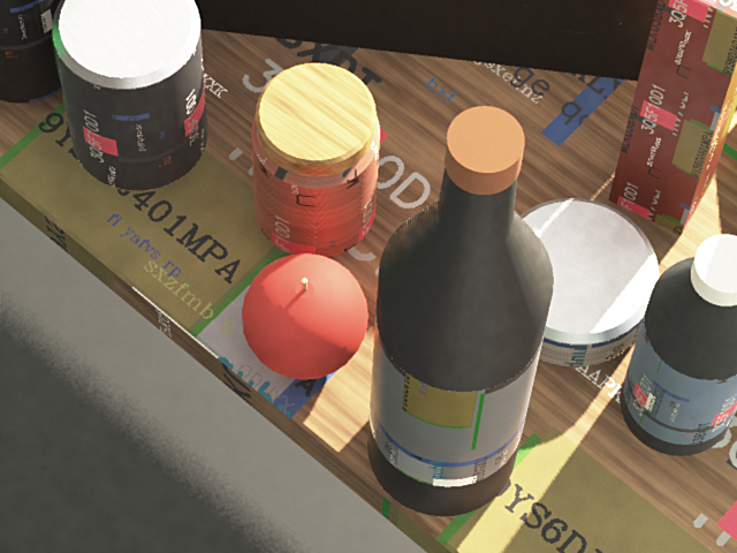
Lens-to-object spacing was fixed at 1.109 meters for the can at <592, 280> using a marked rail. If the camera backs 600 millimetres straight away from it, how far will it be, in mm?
1709
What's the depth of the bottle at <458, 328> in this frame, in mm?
911
